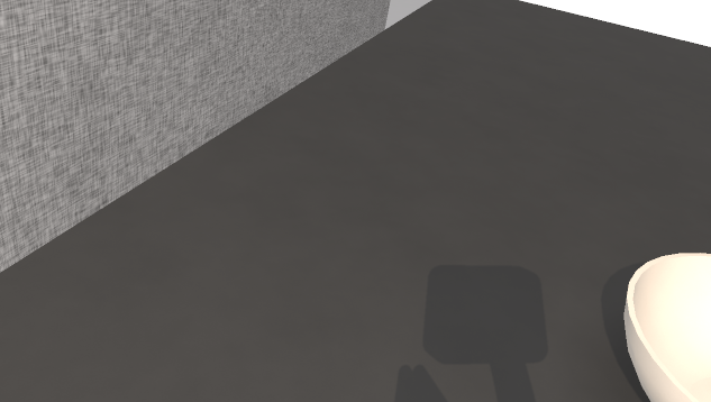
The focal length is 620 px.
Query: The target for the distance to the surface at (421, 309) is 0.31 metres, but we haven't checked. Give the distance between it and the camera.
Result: Close to 0.357 metres.
